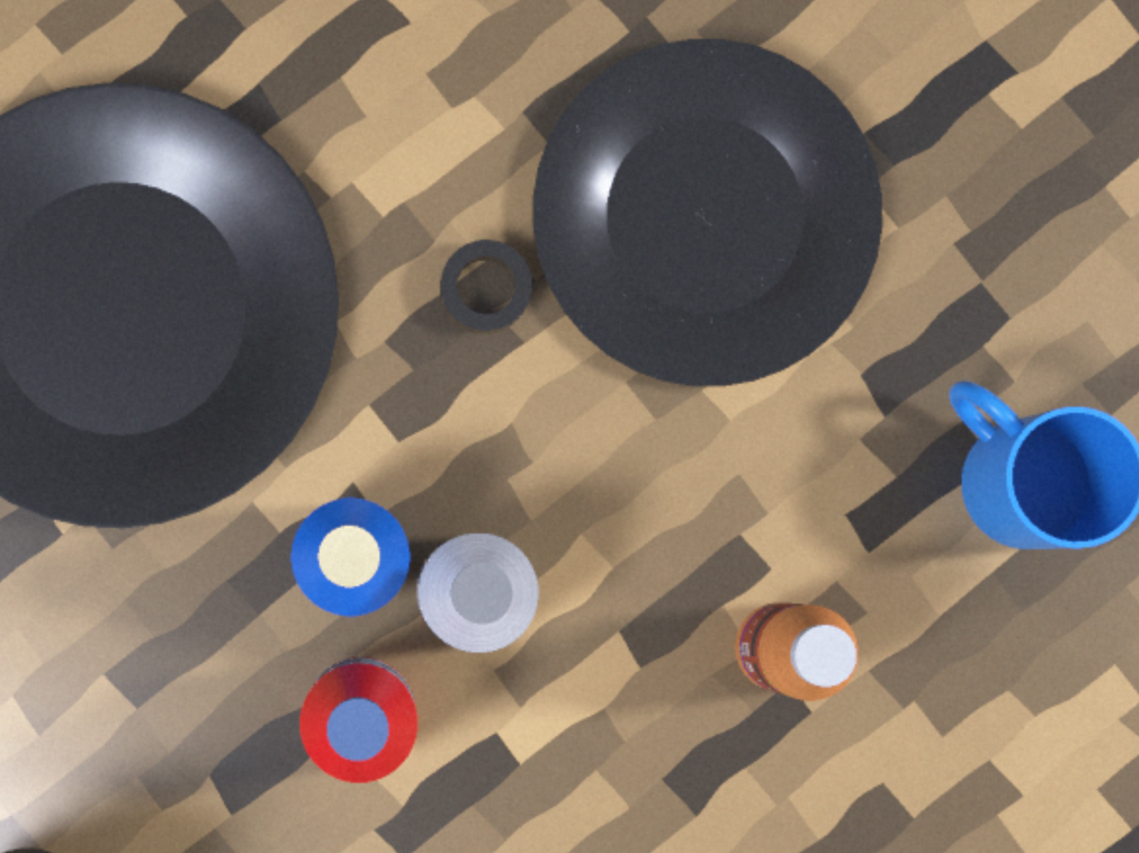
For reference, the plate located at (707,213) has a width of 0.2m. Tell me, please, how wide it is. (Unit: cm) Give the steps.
Physical span = 20.0 cm (given)
So the width is 20.0 cm.
